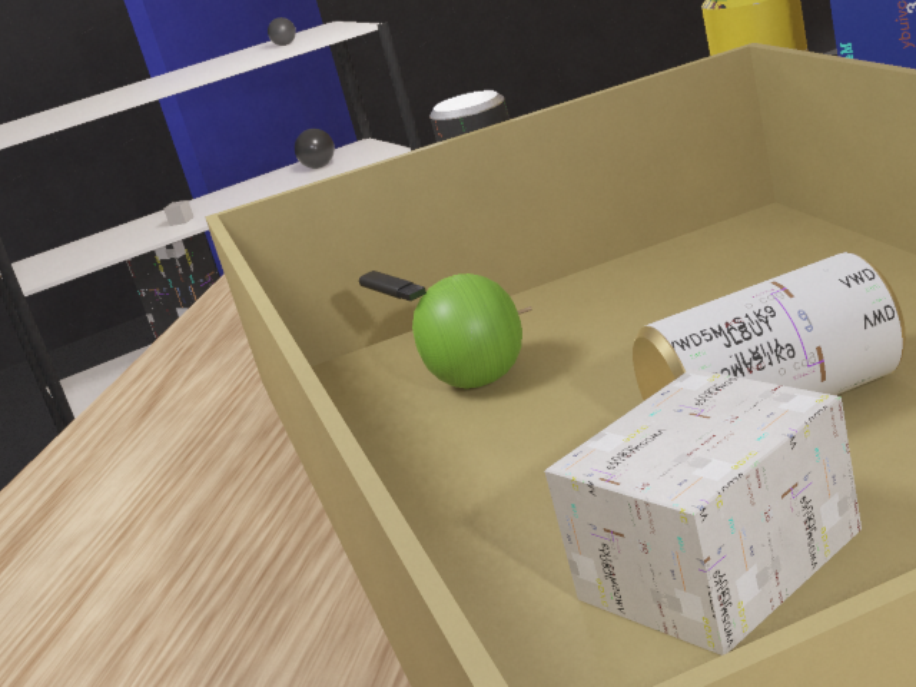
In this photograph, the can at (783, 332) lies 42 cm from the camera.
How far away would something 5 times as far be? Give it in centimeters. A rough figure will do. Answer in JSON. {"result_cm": 210}
